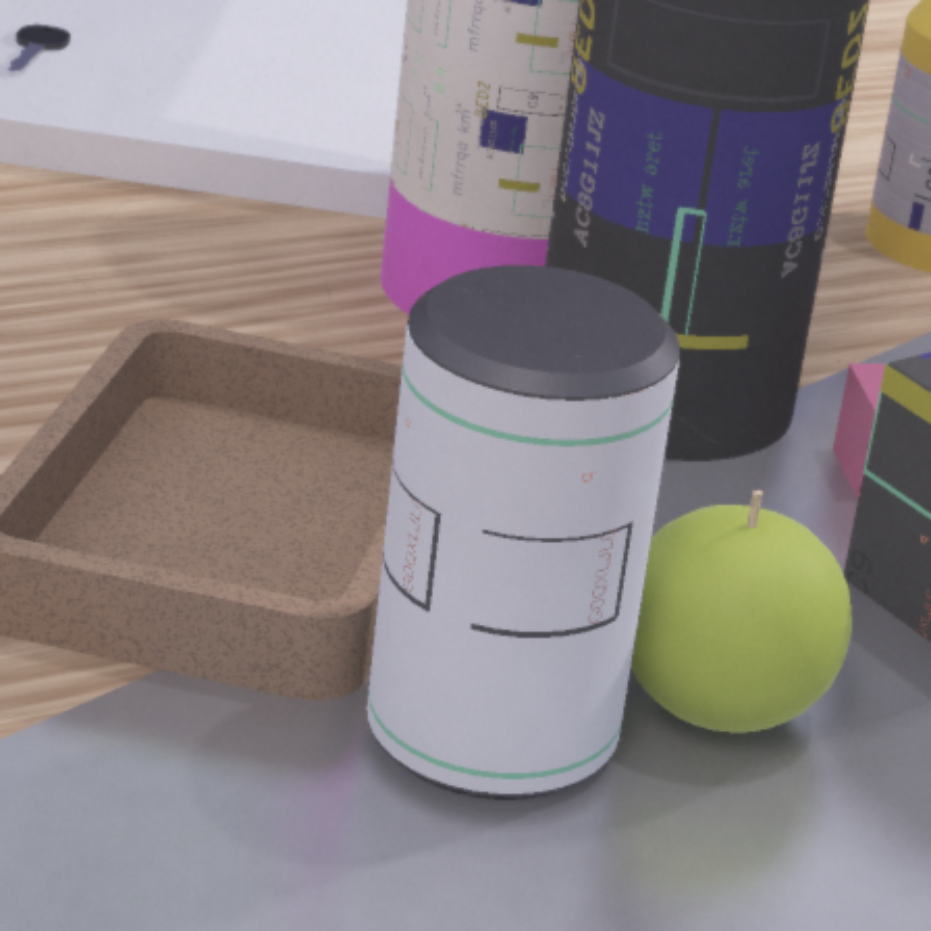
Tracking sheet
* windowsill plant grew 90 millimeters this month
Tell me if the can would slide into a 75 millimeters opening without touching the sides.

Yes.

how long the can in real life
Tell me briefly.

The span of the can along its longest direction is 133 millimeters.

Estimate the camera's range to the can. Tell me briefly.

The distance from the camera to the can is 624 millimeters.

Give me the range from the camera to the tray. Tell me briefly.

The camera sees the tray at a depth of 768 millimeters.

